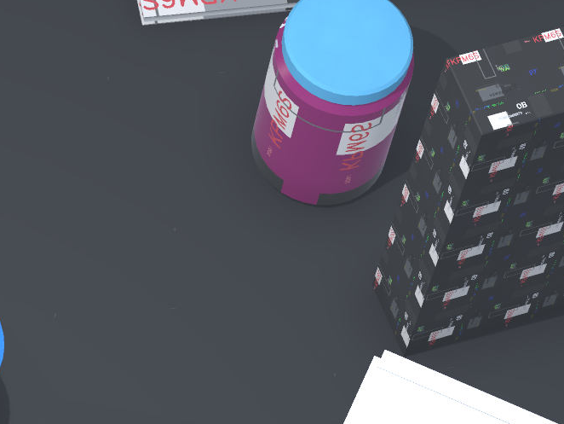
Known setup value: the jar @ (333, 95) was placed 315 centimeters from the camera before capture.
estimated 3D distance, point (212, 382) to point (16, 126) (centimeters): 28
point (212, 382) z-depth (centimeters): 320
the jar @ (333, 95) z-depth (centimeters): 315
